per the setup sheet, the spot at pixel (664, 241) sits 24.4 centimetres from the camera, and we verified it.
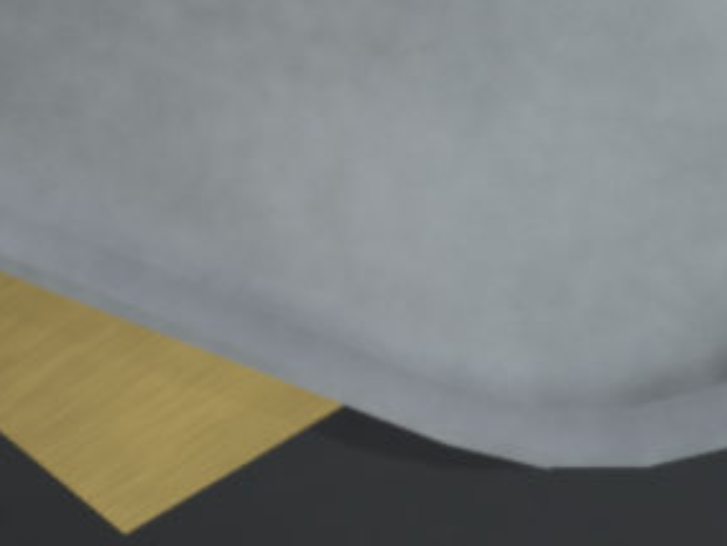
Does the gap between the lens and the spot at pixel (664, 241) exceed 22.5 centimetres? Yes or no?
yes

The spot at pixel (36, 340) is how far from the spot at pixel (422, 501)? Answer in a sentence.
The direct distance between the spot at pixel (422, 501) and the spot at pixel (36, 340) works out to 10.7 centimetres.

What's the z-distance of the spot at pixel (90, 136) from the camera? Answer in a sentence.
The camera sees the spot at pixel (90, 136) at a depth of 23.1 centimetres.

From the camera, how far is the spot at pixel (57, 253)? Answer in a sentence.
Seen from the camera, the spot at pixel (57, 253) lies at a depth of 23.5 centimetres.

